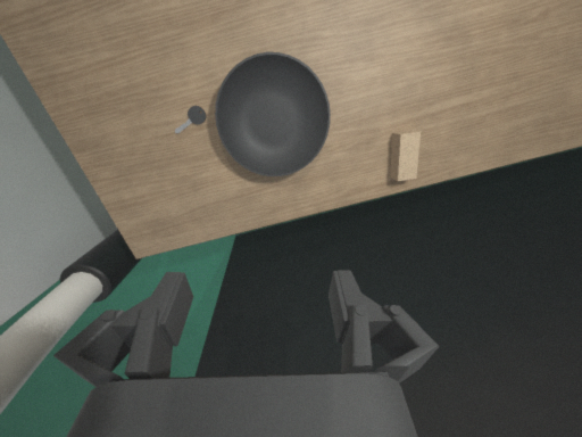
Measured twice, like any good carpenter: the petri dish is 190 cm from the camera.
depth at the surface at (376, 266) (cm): 78
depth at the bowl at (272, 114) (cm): 38
